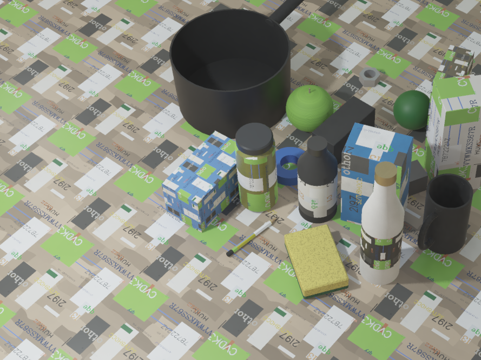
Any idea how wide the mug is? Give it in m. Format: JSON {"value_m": 0.07}
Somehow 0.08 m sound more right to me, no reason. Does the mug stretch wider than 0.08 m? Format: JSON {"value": false}
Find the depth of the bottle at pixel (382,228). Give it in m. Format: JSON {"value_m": 1.45}
